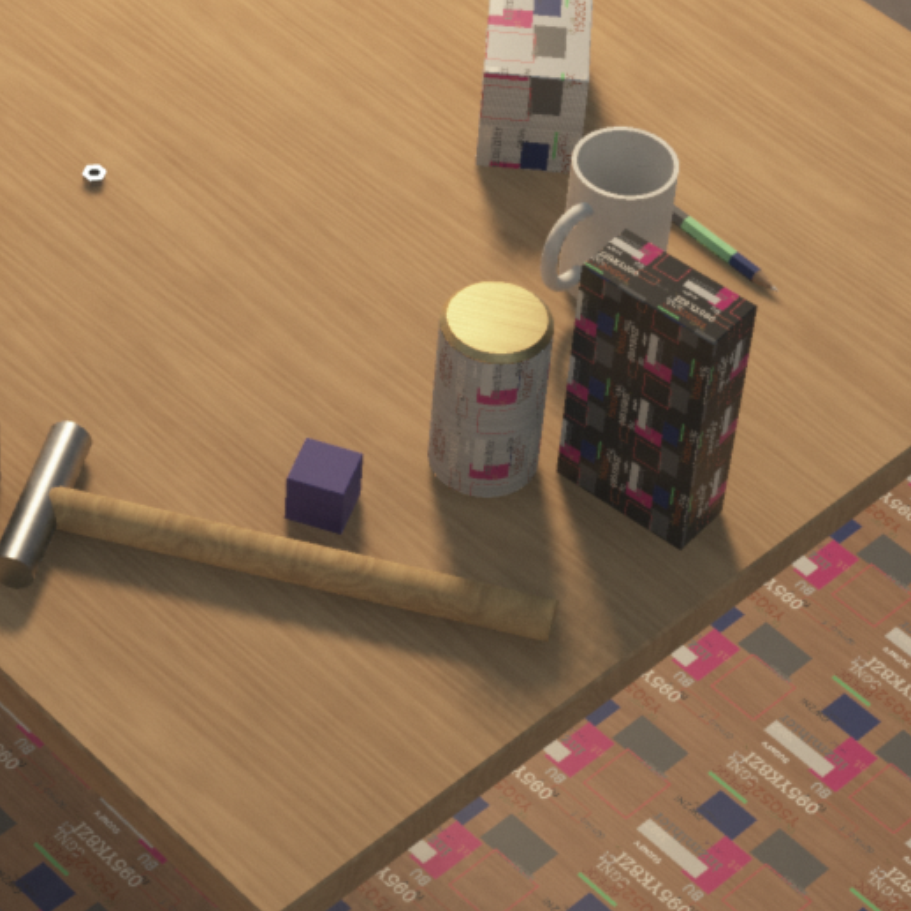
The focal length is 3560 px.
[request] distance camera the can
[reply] 2.03 m.
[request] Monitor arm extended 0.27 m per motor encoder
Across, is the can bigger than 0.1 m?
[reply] No.
